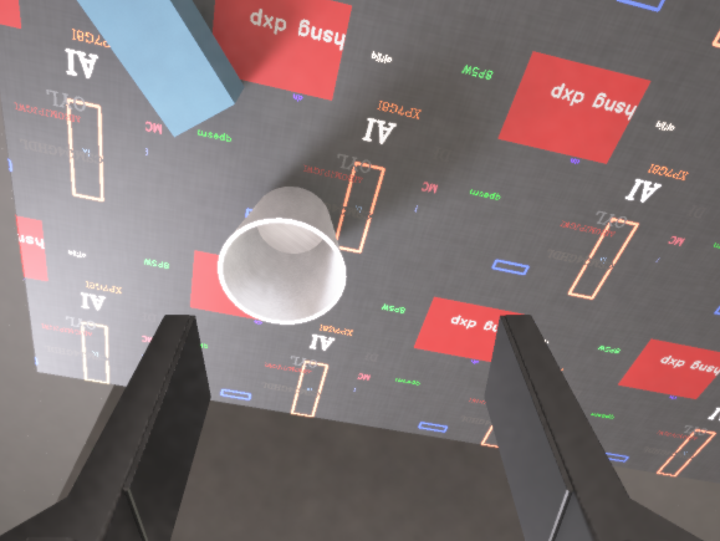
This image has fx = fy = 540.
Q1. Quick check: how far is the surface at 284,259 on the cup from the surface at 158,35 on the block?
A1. 194 millimeters.

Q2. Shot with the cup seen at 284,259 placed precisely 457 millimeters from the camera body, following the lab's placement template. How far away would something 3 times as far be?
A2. 1371 millimeters.

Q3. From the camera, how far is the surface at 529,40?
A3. 375 millimeters.

